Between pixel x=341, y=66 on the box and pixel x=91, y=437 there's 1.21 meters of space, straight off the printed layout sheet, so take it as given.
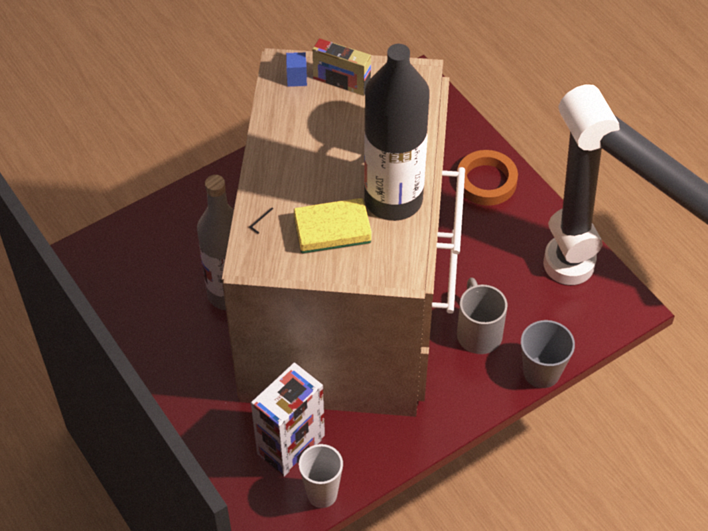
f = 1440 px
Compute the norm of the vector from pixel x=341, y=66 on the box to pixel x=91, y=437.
No need to estimate: it's 1.21 meters.
